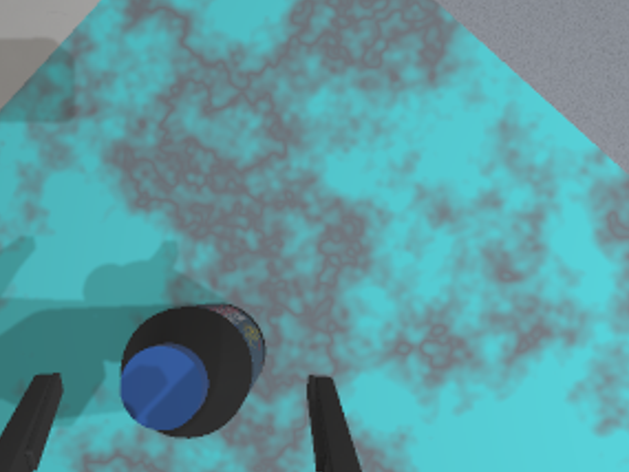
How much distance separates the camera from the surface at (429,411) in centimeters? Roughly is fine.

36

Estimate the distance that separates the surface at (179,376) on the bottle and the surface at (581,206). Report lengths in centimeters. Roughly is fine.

25

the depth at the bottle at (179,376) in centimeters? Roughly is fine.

22

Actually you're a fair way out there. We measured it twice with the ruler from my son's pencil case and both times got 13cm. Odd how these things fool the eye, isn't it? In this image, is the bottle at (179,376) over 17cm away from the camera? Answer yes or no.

No.

